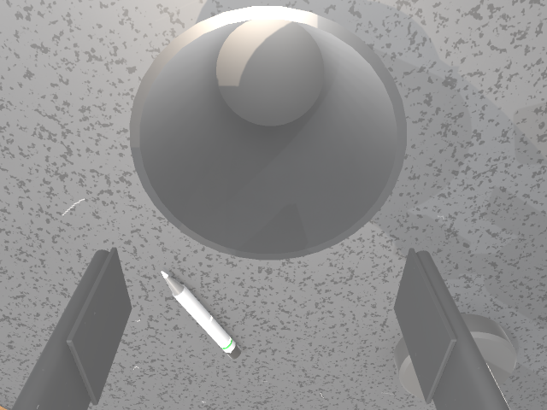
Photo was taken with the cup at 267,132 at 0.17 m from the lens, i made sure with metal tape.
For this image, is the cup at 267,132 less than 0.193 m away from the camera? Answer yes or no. yes
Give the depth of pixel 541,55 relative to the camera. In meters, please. 0.161
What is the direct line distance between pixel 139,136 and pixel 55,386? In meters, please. 0.06
